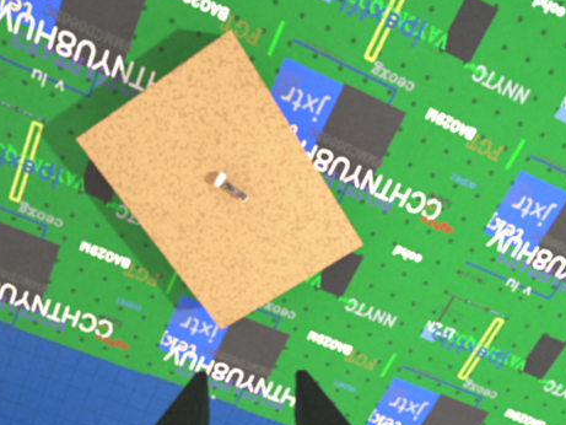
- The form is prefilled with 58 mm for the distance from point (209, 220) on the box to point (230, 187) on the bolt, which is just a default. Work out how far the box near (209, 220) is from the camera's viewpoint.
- That's 372 mm.
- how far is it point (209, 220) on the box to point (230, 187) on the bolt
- Roughly 35 mm.
